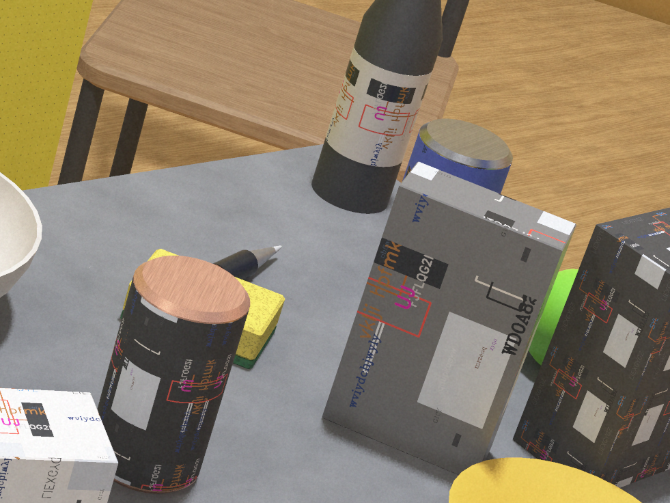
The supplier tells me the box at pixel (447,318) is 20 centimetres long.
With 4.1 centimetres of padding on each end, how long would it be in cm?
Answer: That comes to 28.2 centimetres.
